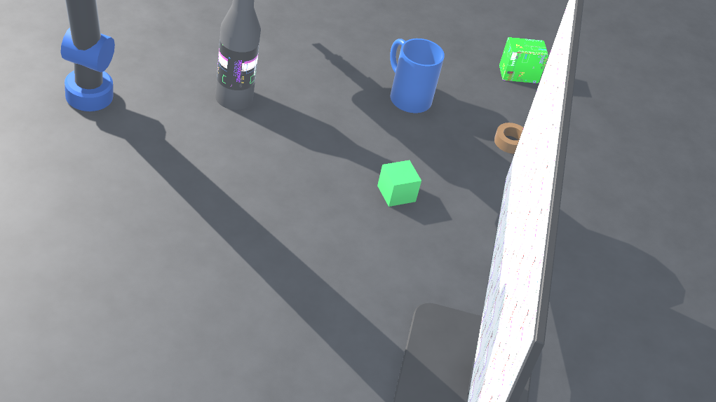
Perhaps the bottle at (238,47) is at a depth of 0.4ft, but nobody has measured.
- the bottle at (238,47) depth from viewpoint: 5.4ft
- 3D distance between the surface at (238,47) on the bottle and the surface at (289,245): 1ft
